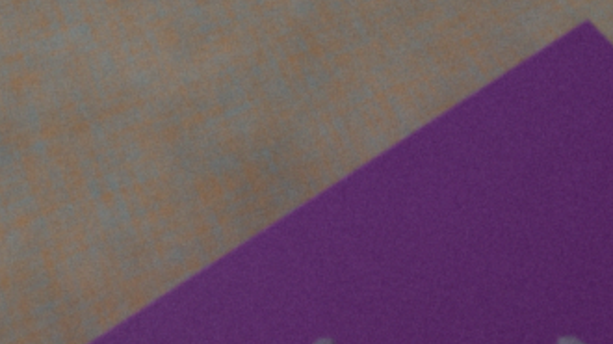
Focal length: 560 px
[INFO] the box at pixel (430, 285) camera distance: 17 cm.
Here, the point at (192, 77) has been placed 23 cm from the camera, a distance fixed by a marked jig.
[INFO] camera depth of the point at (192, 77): 23 cm.
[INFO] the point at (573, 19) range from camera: 22 cm.
